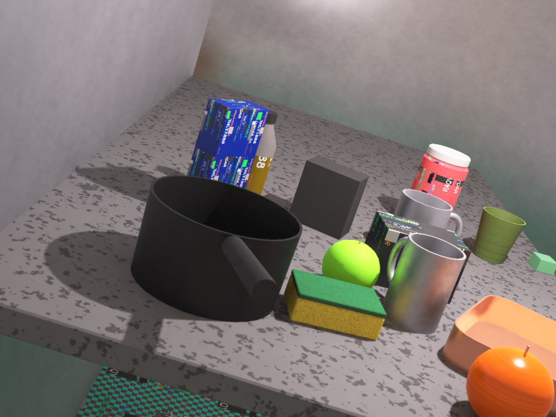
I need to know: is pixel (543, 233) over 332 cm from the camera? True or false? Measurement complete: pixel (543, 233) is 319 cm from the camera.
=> false
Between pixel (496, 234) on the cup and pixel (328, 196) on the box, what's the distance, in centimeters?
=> 28
